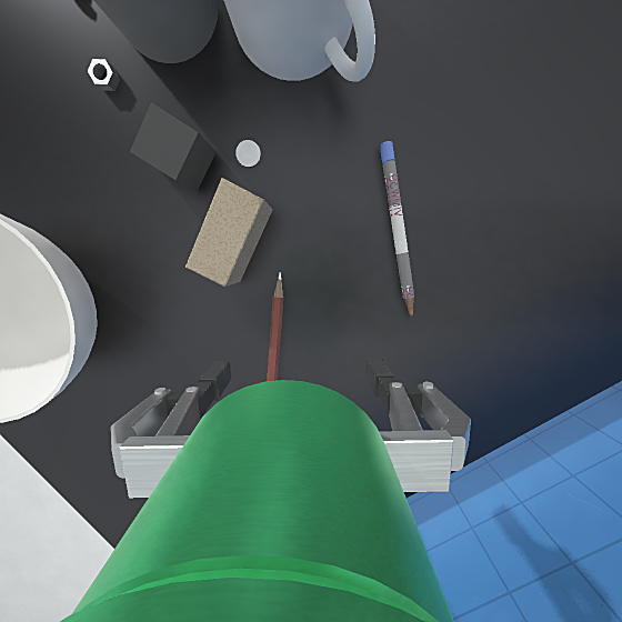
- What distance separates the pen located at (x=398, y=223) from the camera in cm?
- 21.9 centimeters
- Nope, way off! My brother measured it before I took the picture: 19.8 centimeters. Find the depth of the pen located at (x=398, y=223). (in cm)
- 19.8 centimeters
